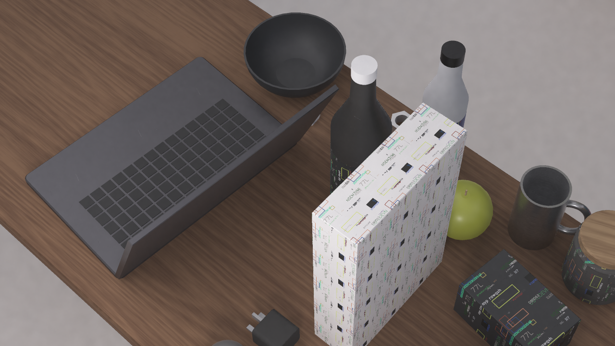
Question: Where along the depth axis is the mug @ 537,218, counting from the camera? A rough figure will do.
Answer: 125 cm

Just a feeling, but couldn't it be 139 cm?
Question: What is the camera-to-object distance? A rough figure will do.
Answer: 125 cm

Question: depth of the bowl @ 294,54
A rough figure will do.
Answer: 151 cm

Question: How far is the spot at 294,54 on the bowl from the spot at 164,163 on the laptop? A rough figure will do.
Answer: 28 cm

